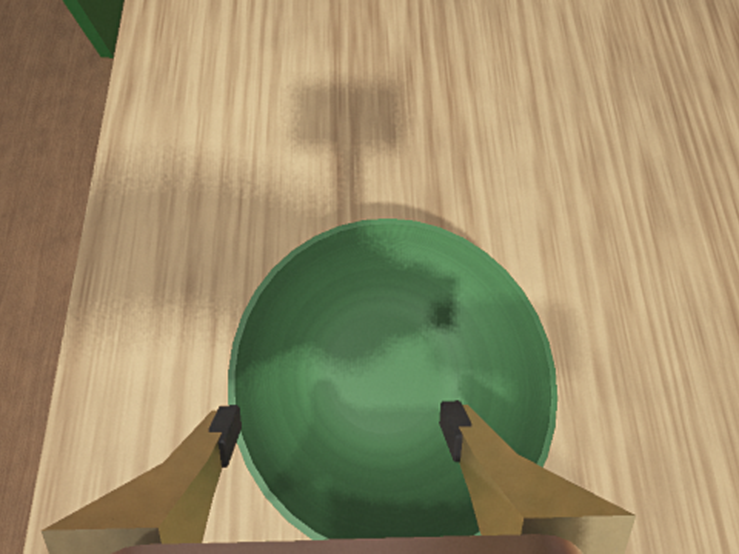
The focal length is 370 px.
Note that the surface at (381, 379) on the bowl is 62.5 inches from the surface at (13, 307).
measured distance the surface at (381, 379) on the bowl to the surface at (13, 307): 62.5 inches.
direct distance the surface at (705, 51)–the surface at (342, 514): 20.1 inches.
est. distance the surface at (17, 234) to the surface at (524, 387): 69.2 inches.
